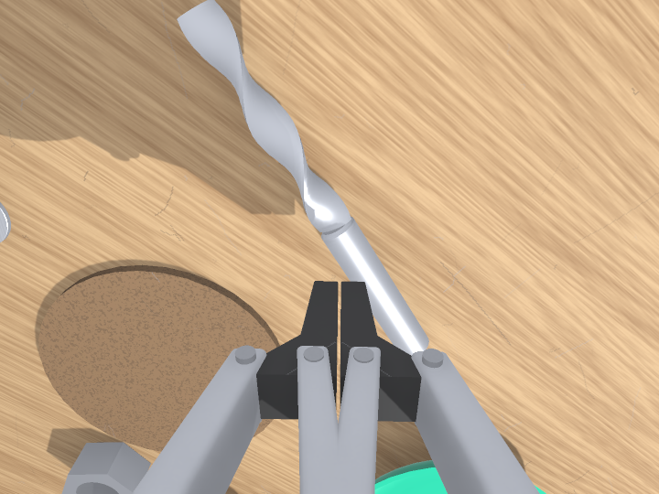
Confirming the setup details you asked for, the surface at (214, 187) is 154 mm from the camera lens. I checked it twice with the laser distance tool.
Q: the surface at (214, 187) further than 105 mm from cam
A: yep
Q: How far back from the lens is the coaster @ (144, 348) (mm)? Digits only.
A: 185
